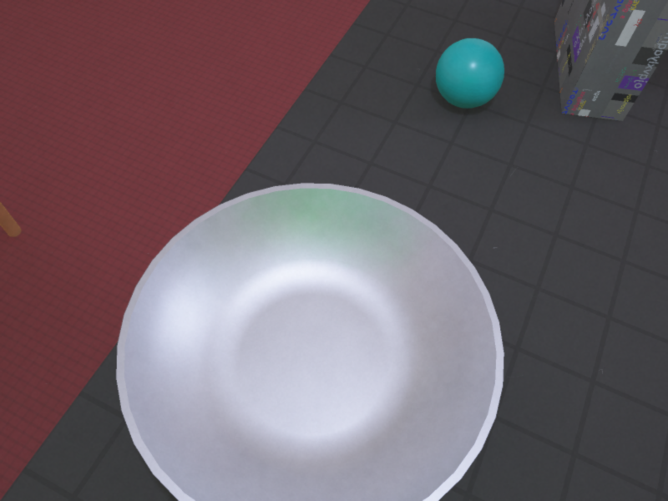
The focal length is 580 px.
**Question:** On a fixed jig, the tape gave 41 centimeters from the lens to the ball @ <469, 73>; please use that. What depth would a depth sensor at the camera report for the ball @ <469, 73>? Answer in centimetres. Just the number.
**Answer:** 41

